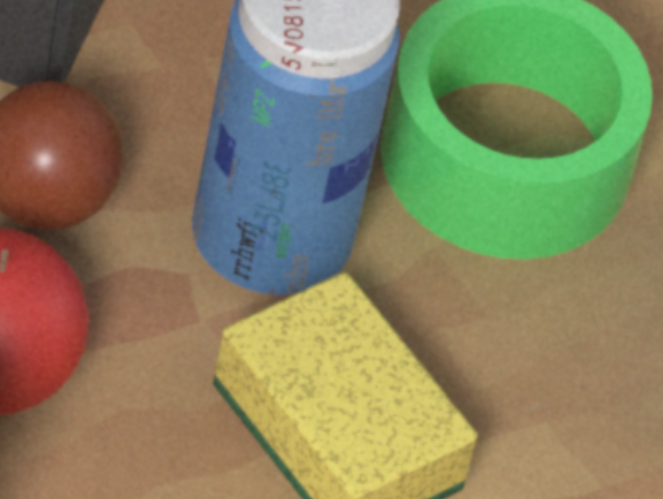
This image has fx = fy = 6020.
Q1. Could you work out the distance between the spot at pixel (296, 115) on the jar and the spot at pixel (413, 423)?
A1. approximately 0.12 m

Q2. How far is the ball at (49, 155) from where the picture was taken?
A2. approximately 2.27 m

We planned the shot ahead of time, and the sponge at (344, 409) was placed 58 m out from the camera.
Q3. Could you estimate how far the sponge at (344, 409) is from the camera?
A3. 58 m can't be right. It looks like about 2.23 m.

